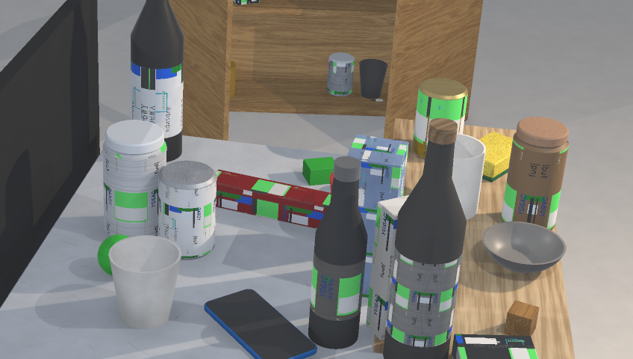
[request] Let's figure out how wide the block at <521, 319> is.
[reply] Roughly 0.03 metres.
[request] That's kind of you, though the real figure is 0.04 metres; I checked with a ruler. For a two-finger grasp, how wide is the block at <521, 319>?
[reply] 0.04 metres.
